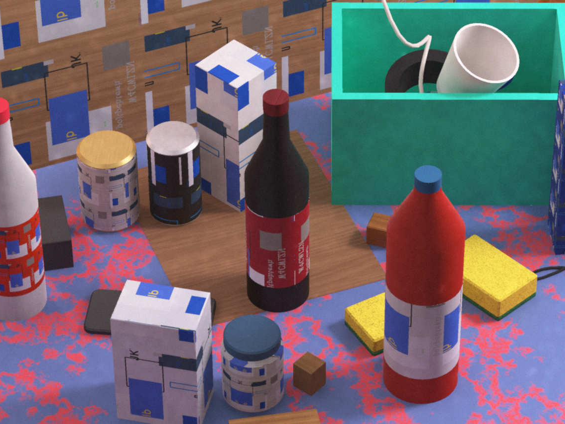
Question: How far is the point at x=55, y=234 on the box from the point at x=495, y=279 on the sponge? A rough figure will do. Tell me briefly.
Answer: It's about 0.5 meters.

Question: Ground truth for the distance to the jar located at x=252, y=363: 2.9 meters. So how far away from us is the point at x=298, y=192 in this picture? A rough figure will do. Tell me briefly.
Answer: 3 meters from the camera.

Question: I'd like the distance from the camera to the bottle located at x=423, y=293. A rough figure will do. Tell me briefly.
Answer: Depth: 2.8 meters.

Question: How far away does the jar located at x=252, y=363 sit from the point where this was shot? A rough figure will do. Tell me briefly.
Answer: The depth is 2.9 meters.

